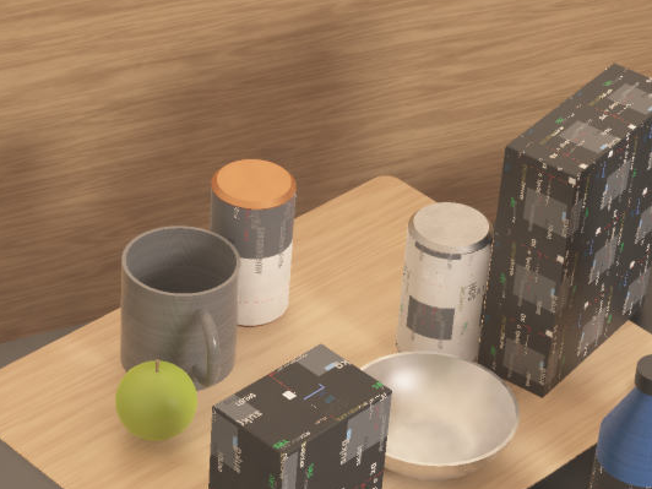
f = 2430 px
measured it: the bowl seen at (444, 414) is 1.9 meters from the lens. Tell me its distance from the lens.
1.9 meters.
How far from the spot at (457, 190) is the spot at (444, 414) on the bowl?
Approx. 0.61 meters.
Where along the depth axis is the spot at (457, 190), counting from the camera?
Approx. 2.48 meters.
